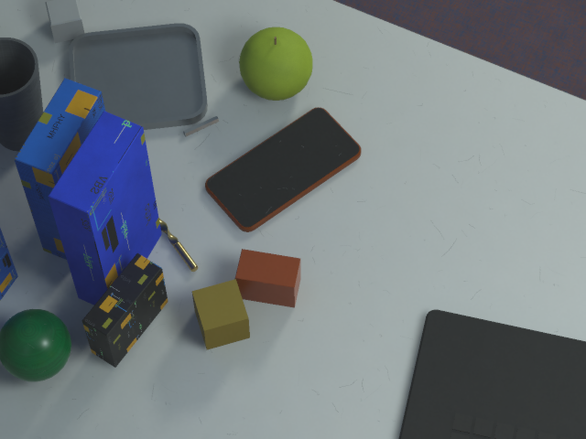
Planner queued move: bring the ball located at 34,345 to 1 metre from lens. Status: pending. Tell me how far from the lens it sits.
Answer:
I'd estimate 1.33 metres.
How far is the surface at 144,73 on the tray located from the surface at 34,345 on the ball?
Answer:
It comes to 0.35 metres.
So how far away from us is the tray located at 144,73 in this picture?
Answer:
Maybe 1.55 metres.
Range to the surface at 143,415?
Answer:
It's about 1.37 metres away.
